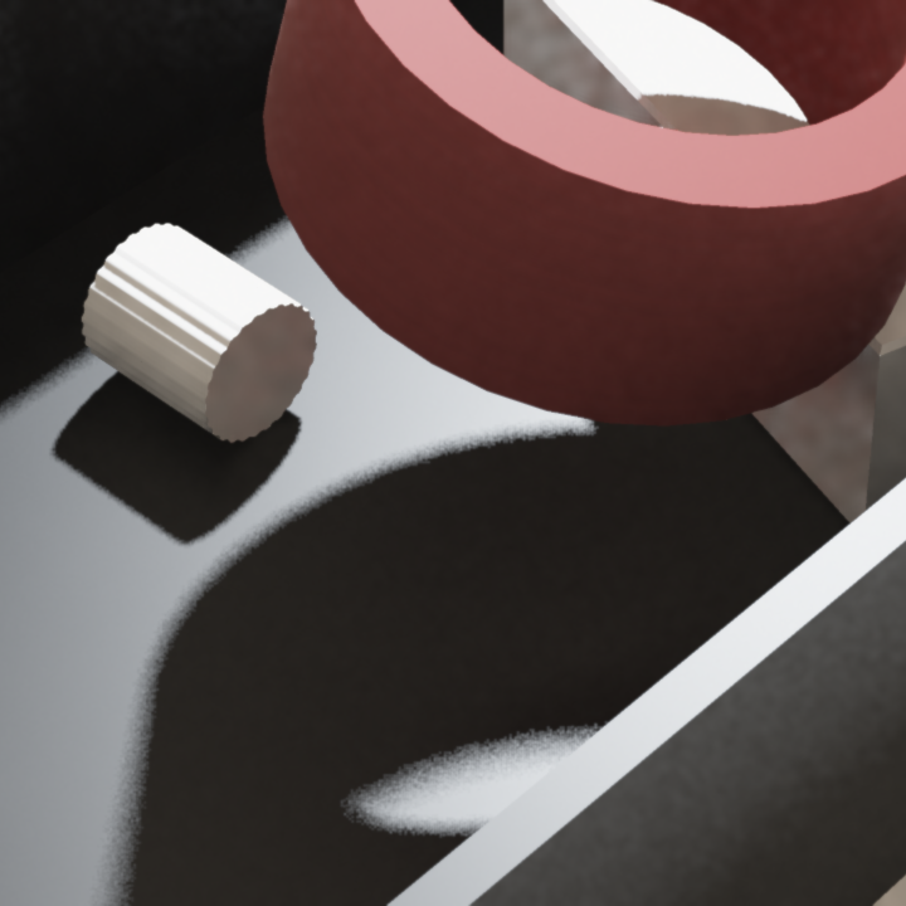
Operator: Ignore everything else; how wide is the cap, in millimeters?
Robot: 24 millimetres
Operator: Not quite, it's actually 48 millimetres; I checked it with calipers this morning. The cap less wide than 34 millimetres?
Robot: no
